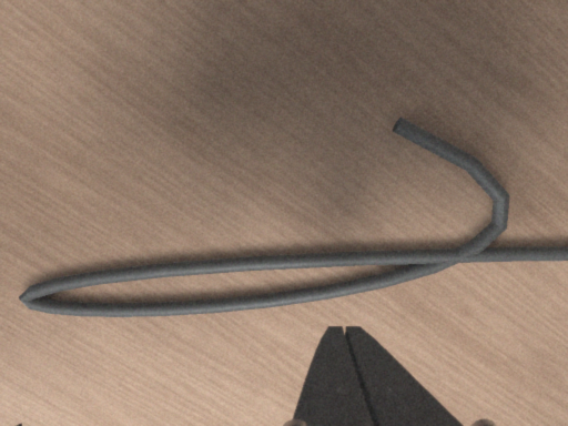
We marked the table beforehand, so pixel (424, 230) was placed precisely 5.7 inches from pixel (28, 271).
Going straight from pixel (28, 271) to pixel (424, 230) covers 5.7 inches.
